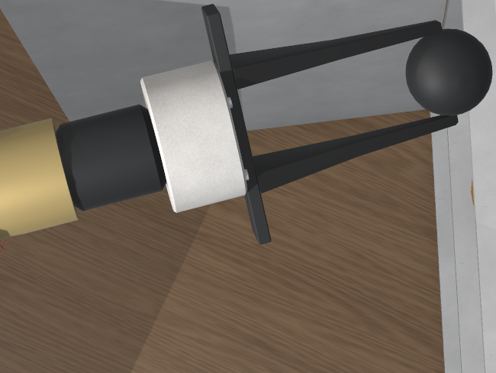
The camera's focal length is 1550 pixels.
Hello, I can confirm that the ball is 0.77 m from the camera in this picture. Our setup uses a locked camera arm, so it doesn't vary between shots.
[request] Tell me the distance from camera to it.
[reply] 0.77 m
